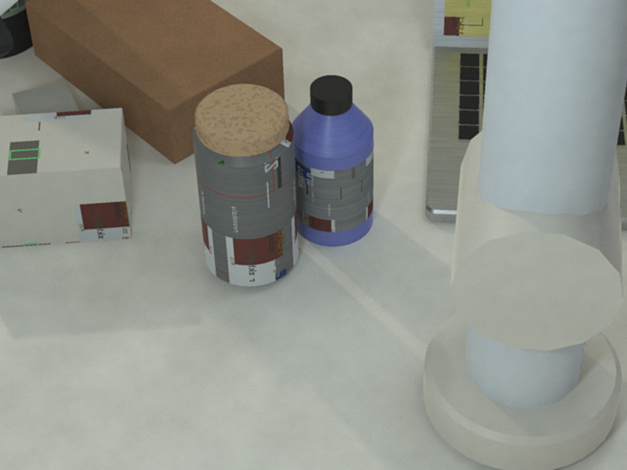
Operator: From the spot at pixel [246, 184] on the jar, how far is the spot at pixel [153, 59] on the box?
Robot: Close to 22.6 centimeters.
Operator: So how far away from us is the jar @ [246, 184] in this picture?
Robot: 101 centimeters from the camera.
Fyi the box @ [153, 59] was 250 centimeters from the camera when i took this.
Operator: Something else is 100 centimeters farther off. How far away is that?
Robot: Going by the figure you gave, it's 350 centimeters.
